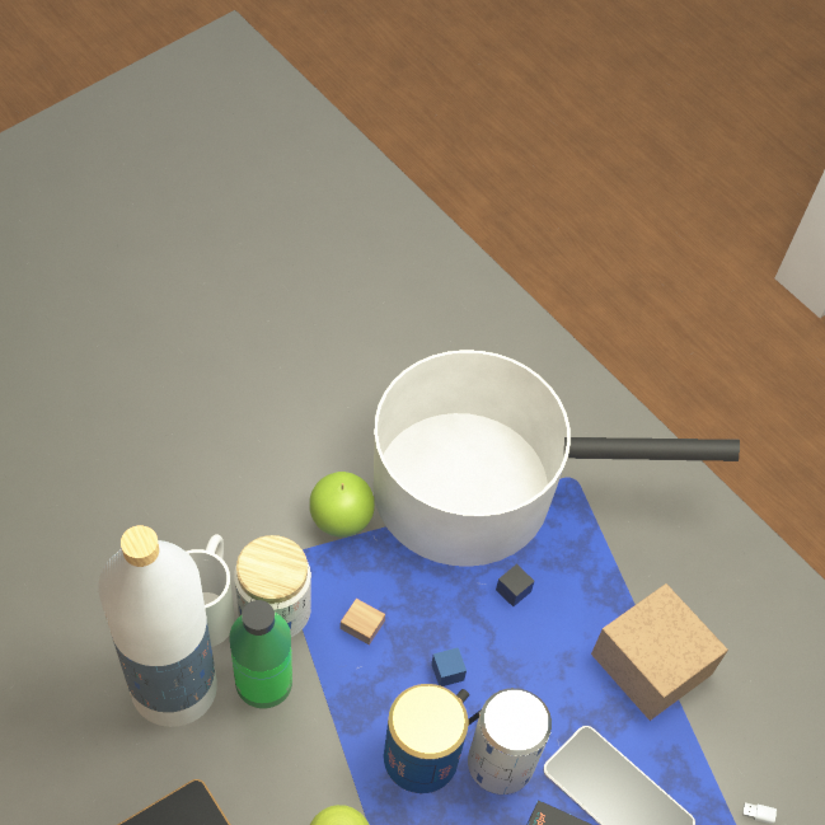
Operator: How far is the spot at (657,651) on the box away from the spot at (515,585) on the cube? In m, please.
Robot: 0.16 m
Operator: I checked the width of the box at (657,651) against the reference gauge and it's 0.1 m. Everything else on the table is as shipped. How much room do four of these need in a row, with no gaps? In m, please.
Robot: 0.4 m
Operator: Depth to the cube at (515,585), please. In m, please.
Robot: 1.41 m
